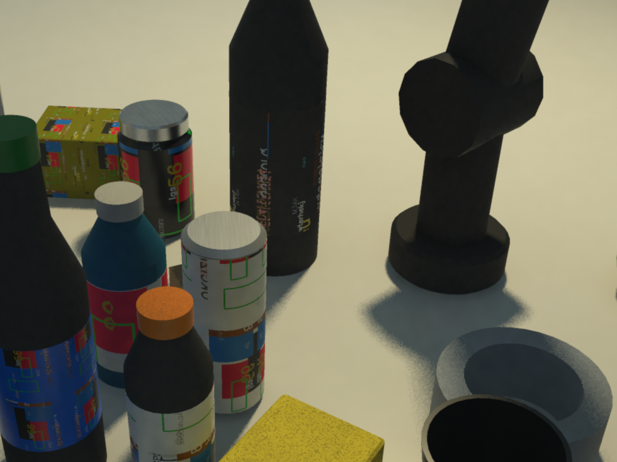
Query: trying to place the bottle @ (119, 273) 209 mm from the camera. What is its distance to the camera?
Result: approx. 552 mm
